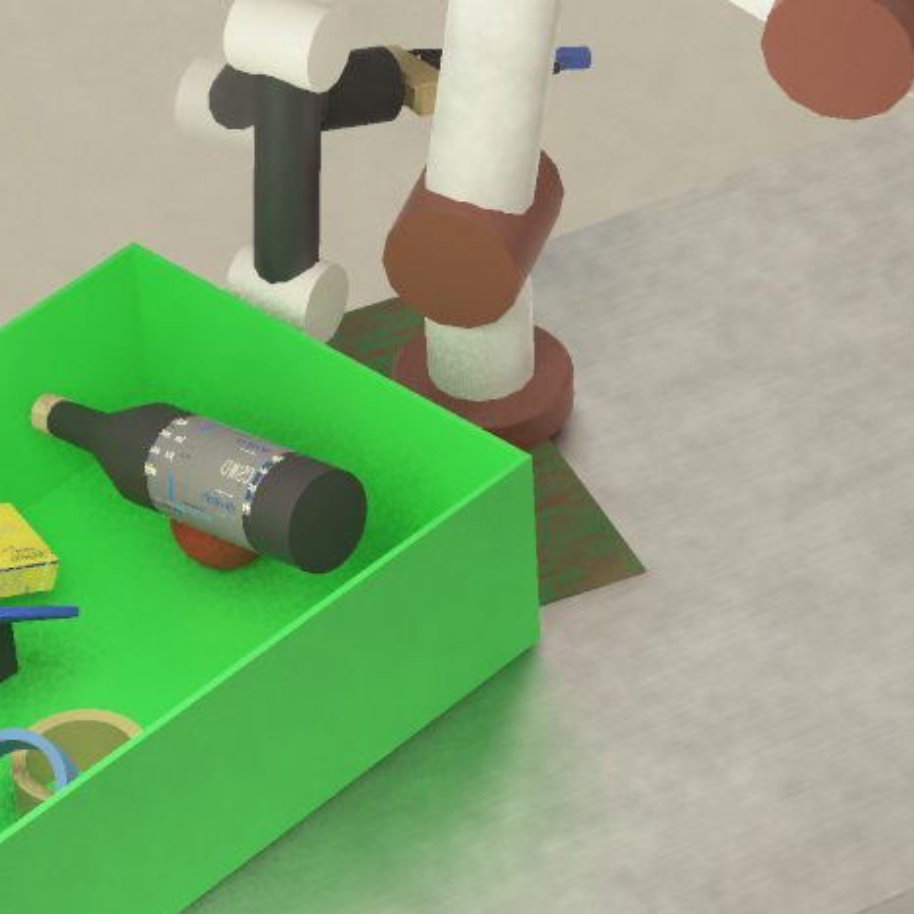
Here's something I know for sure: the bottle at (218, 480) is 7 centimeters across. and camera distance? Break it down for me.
Physical span ~ 7.0 cm (from the question)
Opposite edges: (178, 519), (217, 421)
Span in the image = sqrt((217 - 178)**2 + (519 - 421)**2) = 105 px
Focal length ~ 4990 px
Depth = focal length * physical span / span in the image = 4990 * 7.0 / 105 = 332.7 cm
